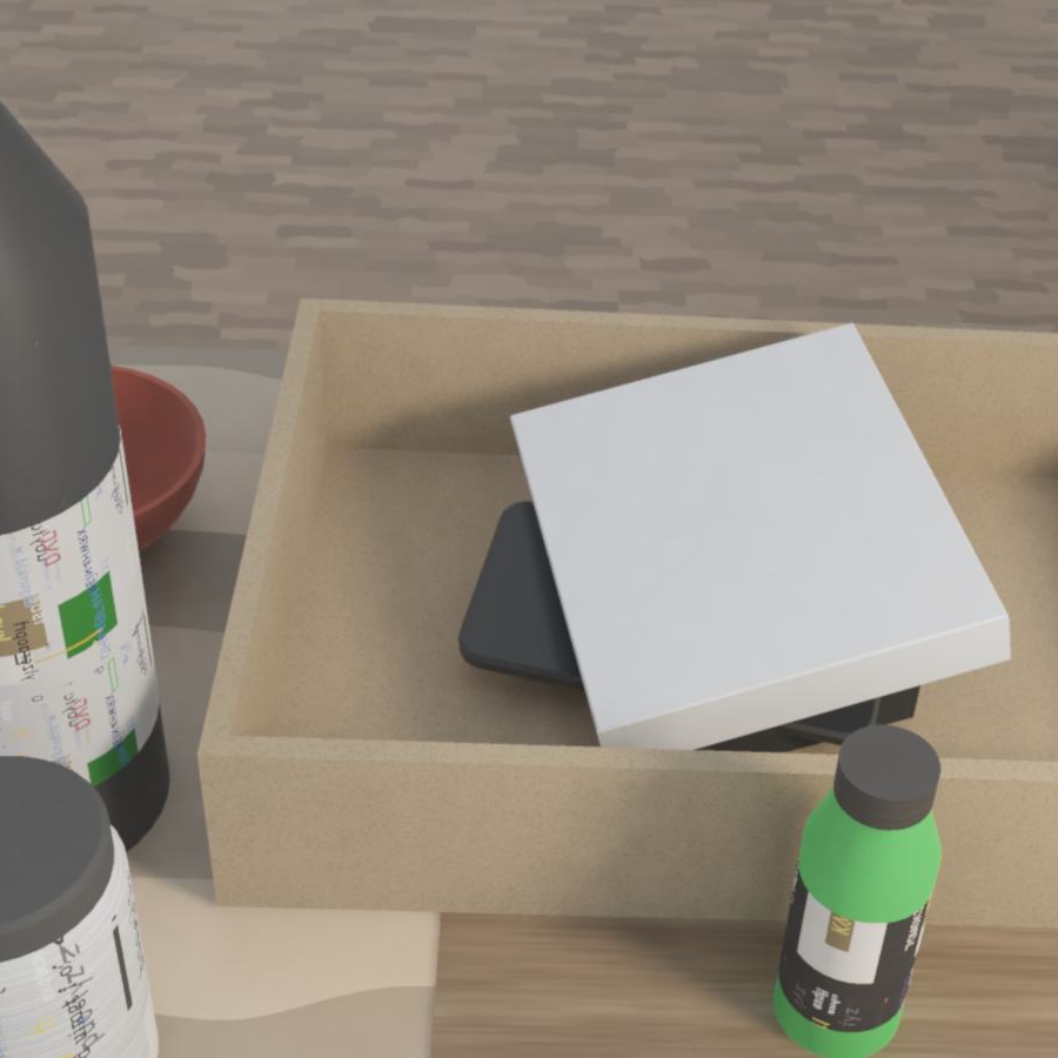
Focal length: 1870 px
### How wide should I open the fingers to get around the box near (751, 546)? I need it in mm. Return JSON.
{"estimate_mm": 144}

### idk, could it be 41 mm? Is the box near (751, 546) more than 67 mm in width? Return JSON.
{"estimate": true}

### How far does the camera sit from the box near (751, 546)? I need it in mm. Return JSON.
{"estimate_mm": 677}

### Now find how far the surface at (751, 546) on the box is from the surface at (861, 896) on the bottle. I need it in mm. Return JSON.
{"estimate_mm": 163}

